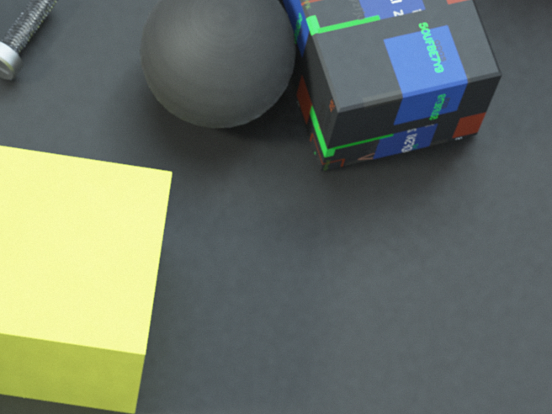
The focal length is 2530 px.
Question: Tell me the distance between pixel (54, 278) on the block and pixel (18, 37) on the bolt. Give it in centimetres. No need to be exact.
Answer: 9 centimetres.

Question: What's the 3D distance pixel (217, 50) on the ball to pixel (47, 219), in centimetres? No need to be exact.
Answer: 6 centimetres.

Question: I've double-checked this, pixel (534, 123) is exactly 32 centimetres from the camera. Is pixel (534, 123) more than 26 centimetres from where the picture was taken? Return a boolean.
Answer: True

